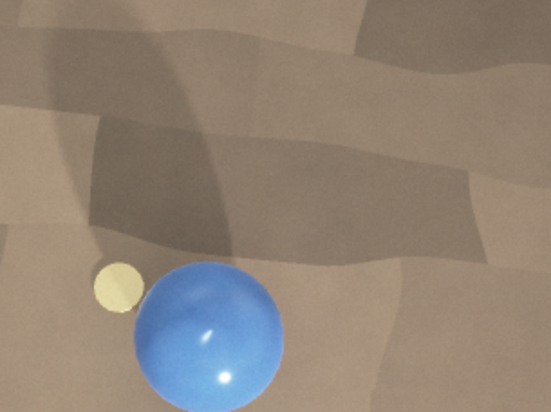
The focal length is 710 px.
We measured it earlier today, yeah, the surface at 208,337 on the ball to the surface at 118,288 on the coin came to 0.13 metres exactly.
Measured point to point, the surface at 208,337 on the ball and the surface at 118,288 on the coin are 0.13 metres apart.
